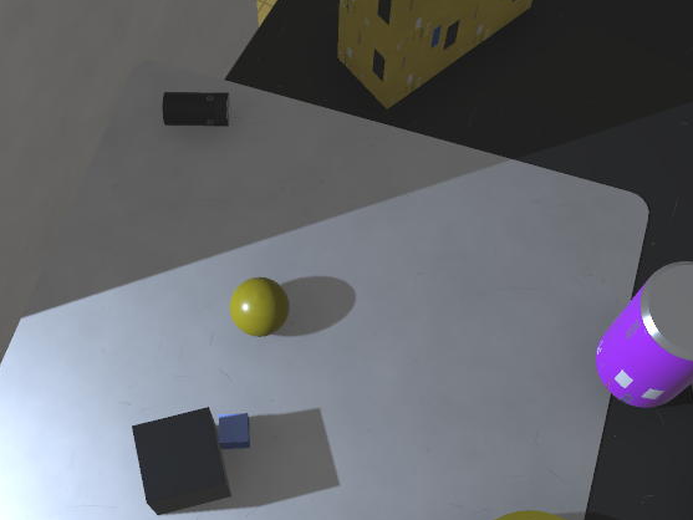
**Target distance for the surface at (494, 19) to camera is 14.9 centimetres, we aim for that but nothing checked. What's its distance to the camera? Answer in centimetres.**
85 centimetres

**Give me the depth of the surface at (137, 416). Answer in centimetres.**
74.2 centimetres

